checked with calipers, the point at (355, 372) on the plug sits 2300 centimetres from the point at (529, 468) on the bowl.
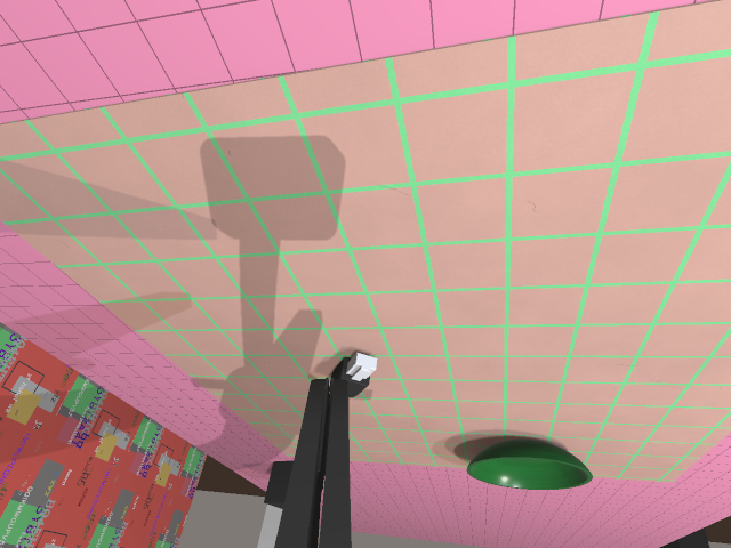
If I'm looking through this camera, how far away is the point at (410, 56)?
Approximately 11.1 centimetres
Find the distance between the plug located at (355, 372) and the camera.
Approximately 23.8 centimetres
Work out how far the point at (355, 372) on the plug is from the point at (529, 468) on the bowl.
It looks closer to 20.1 centimetres, so I'd double-check that 2300 centimetres.
